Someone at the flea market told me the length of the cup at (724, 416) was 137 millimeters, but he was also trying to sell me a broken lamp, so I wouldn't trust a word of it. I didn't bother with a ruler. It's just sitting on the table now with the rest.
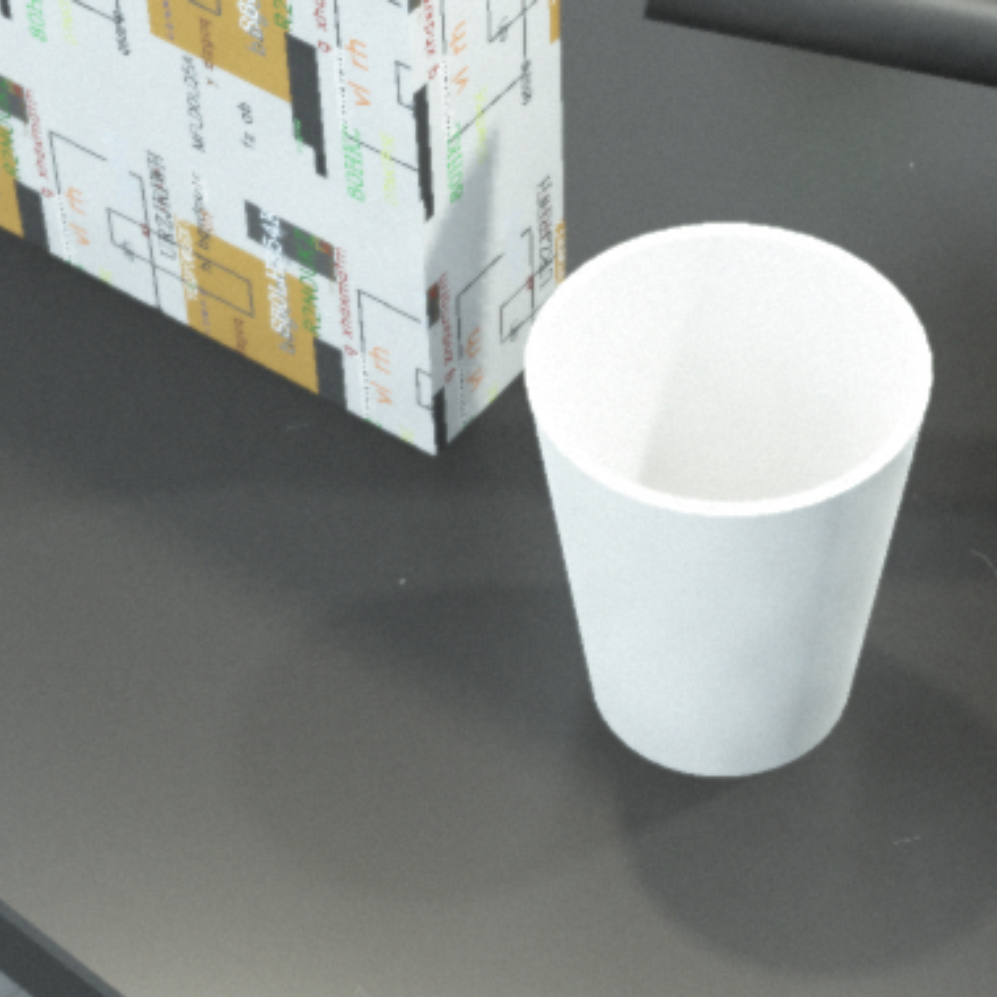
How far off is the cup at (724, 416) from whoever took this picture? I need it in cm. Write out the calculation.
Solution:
True size ≈ 12.0 cm
Opposite edges: (697, 227), (809, 749)
Size in pixels = sqrt((809 - 697)^2 + (749 - 227)^2) = 534 px
Focal length ≈ 3790 px
Distance from the camera = focal length * true size / size in pixels = 3790 * 12.0 / 534 = 85.2 cm
